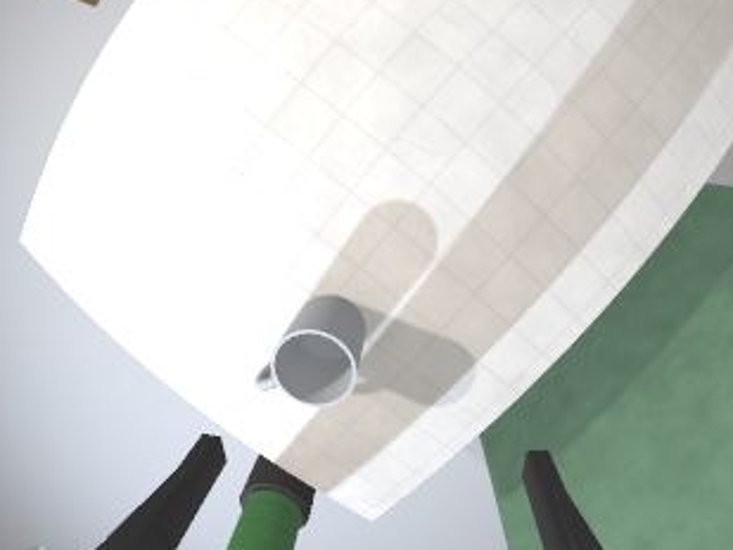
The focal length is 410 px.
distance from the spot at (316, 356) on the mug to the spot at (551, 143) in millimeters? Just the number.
297
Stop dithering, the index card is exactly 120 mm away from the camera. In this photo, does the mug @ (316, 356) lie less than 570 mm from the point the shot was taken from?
Yes
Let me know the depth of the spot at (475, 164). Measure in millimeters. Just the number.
341
